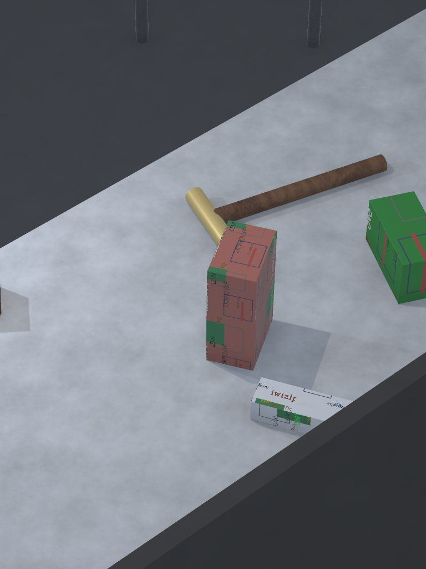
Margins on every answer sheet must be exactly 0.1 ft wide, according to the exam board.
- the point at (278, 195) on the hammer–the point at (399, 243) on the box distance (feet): 0.7
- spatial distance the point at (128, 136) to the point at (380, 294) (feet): 5.1
